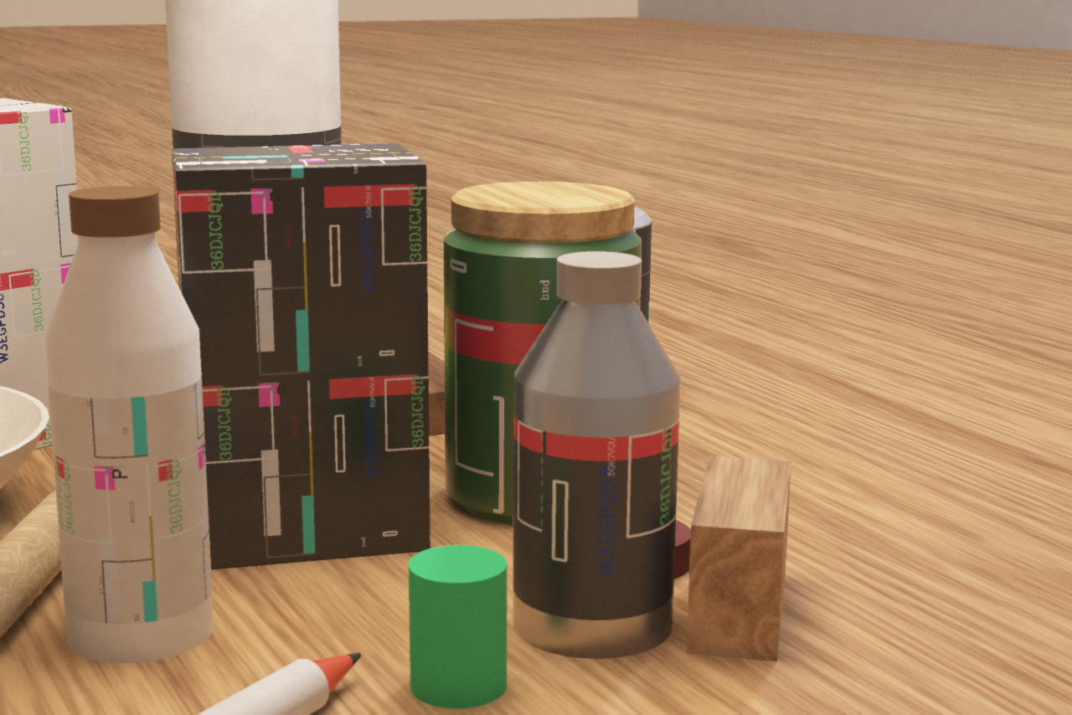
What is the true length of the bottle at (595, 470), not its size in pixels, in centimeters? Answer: 14.6 cm
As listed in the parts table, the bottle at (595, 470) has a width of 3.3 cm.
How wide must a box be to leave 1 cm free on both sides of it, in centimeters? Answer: 5.3 cm
